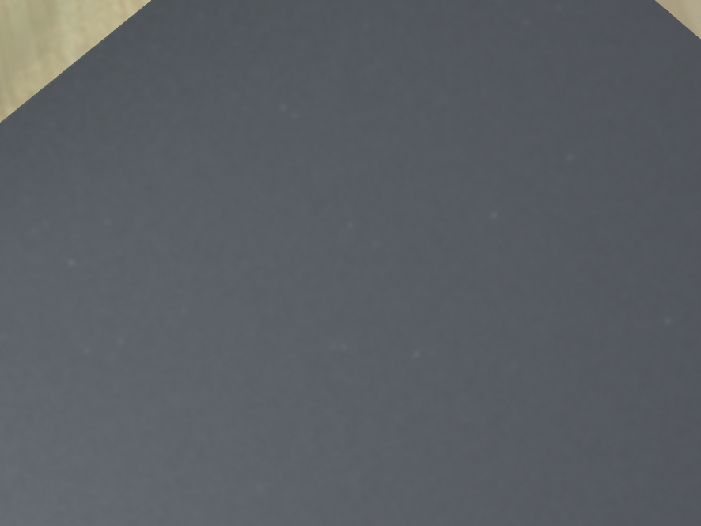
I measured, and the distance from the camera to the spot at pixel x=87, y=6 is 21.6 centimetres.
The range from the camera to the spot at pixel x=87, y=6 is 21.6 centimetres.
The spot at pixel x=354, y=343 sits 15.2 centimetres from the camera.
